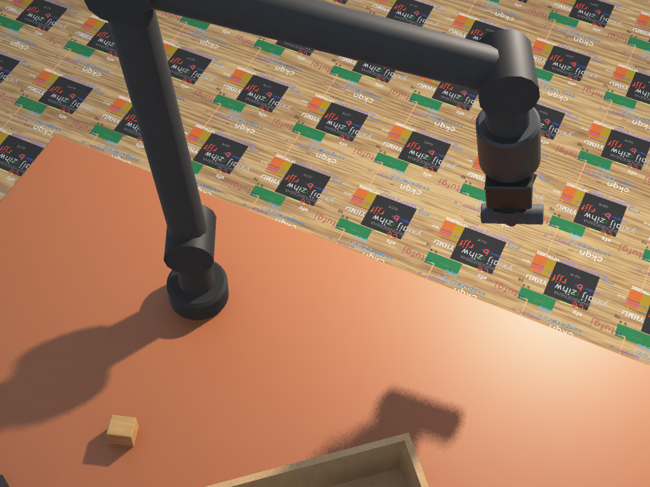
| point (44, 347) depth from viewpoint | 128.6 cm |
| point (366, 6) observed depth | 271.8 cm |
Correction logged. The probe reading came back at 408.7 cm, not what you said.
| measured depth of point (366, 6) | 408.7 cm |
